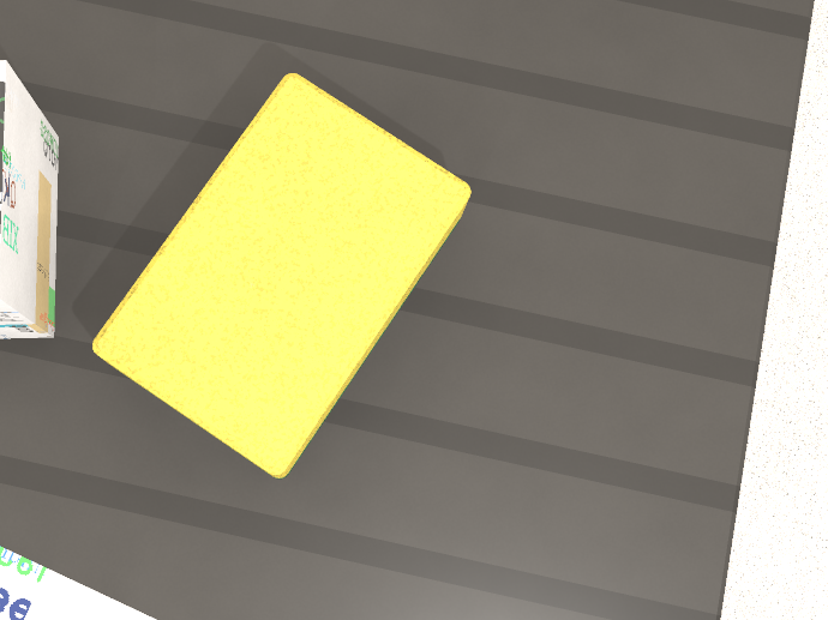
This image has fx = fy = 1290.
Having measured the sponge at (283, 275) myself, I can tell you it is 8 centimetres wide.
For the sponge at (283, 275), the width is 8 centimetres.
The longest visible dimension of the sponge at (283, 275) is 12 centimetres.
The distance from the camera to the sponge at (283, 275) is 44 centimetres.
